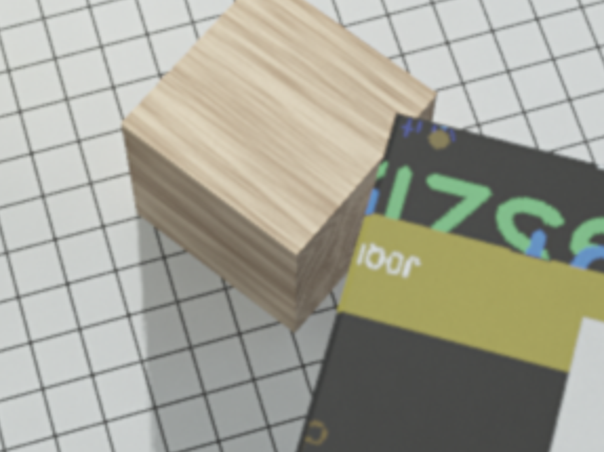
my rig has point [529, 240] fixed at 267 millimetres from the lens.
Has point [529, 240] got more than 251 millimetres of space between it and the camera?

yes

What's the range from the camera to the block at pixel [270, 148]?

about 422 millimetres

